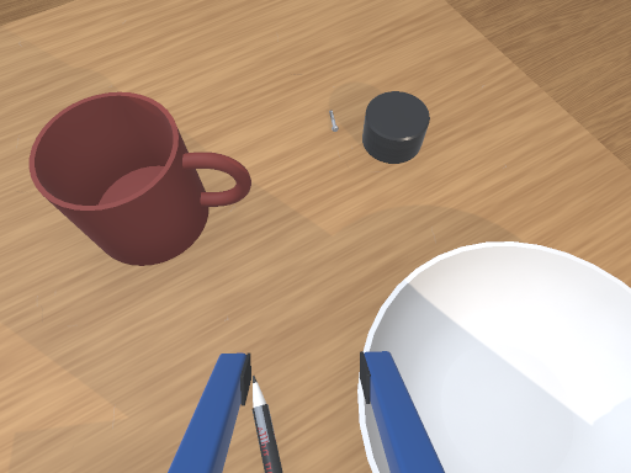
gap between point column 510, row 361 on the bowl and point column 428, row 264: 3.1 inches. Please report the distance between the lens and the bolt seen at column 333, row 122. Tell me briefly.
13.1 inches from the camera.
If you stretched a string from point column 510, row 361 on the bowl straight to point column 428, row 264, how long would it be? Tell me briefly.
3.1 inches, going by the figure you gave.
